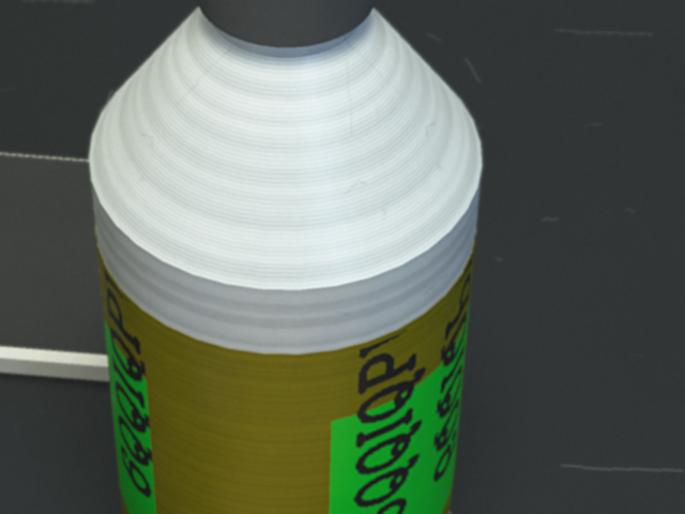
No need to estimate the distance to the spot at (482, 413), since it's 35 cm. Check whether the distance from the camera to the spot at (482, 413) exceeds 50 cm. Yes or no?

No

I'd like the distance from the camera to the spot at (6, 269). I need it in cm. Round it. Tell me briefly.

36 cm.

